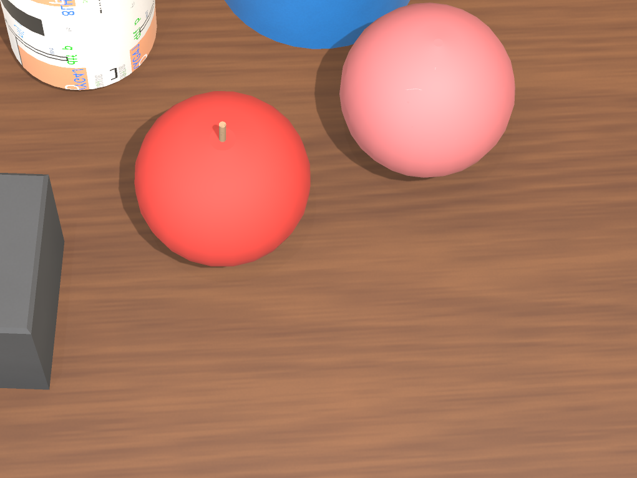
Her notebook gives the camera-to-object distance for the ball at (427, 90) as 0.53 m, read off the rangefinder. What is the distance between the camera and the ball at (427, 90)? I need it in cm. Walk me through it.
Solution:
Depth ≈ 53.0 cm (from the question)
So the depth is 53.0 cm.
